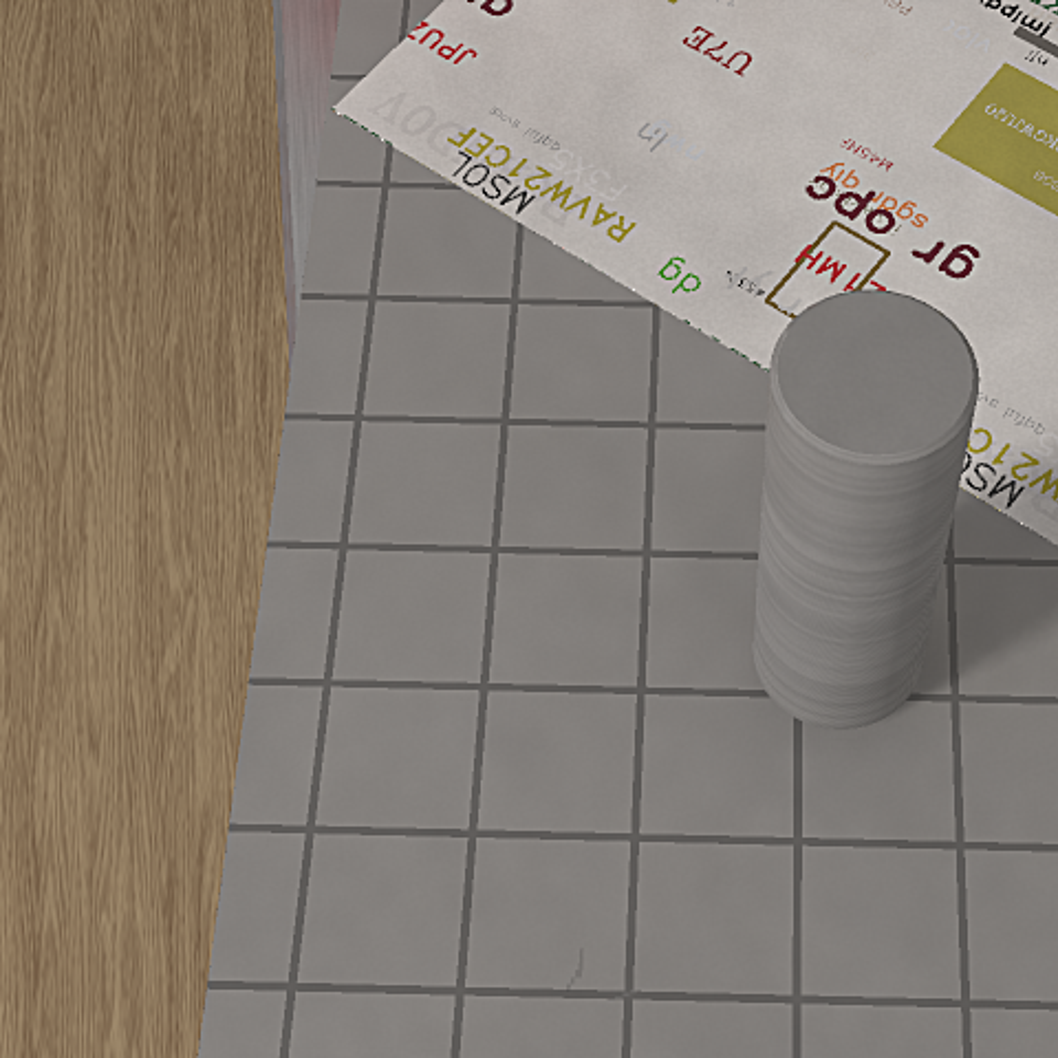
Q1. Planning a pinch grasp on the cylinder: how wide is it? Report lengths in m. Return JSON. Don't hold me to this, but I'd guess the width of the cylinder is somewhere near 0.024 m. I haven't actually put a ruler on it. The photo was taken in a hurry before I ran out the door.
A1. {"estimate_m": 0.027}

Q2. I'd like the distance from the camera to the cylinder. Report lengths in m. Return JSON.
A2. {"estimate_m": 0.313}

